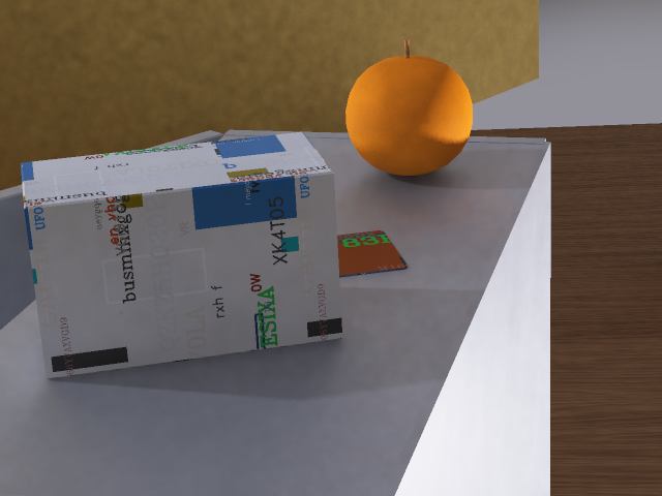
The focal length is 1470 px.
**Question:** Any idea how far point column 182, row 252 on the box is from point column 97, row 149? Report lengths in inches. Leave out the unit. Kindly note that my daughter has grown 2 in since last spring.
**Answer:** 150

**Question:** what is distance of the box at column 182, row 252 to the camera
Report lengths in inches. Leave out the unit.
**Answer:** 23

